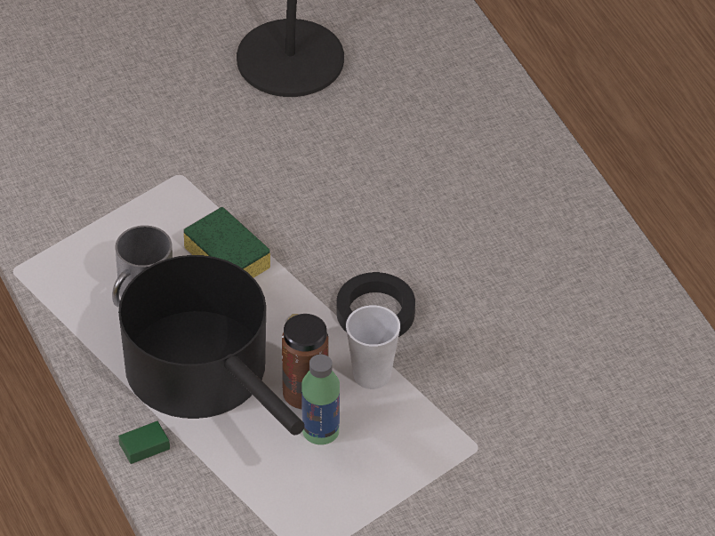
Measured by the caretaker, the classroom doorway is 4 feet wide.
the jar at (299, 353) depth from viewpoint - 13 feet.
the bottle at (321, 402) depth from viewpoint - 13 feet.
